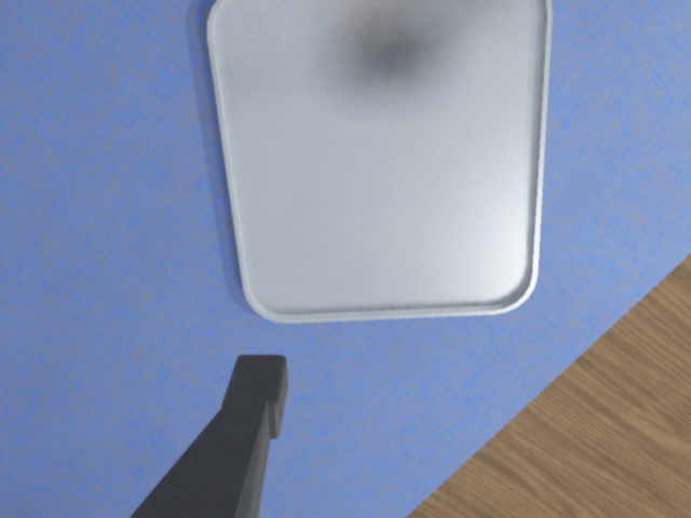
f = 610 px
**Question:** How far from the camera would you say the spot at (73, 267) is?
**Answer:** 40.4 centimetres

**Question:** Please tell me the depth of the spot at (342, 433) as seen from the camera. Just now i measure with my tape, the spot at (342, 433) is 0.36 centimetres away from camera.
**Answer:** Roughly 45 centimetres. The 0.36 centimetres figure must have the wrong number or unit.

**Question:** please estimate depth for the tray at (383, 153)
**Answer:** 36.6 centimetres

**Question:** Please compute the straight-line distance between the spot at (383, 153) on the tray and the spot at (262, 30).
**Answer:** 9.7 centimetres

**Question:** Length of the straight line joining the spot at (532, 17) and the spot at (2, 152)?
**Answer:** 32.2 centimetres

